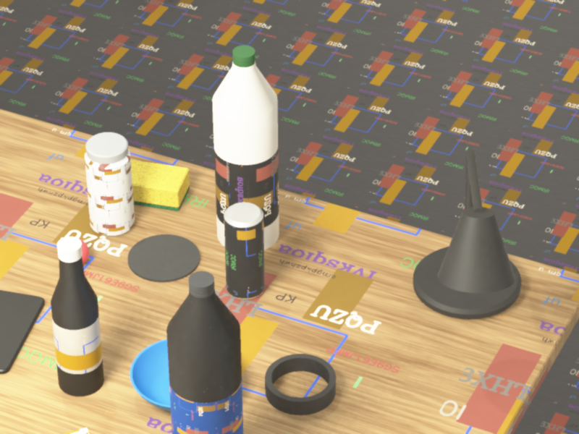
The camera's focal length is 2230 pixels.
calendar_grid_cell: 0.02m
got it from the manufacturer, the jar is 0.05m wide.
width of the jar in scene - 0.05m.
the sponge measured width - 0.07m.
